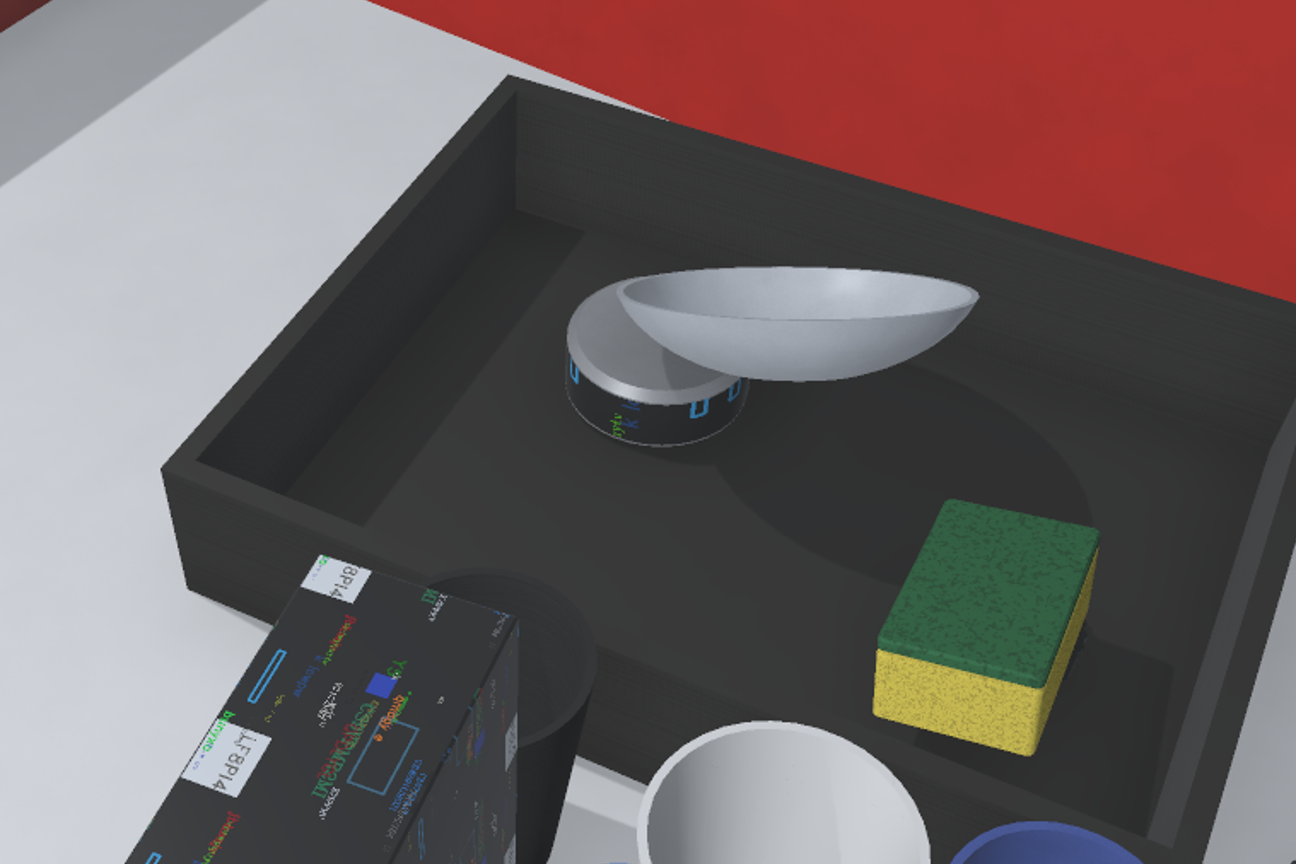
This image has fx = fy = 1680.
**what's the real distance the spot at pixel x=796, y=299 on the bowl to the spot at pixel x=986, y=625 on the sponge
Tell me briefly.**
It comes to 218 mm.

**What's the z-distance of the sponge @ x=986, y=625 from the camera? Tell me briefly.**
Around 612 mm.

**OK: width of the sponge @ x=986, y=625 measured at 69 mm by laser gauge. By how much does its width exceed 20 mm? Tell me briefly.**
That would be 49 mm.

